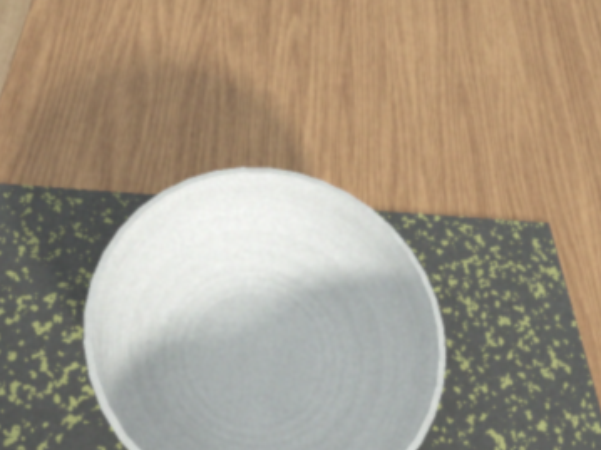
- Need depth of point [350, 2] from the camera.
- 49.7 centimeters
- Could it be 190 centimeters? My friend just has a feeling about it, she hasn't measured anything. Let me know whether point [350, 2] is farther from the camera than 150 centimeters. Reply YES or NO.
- NO
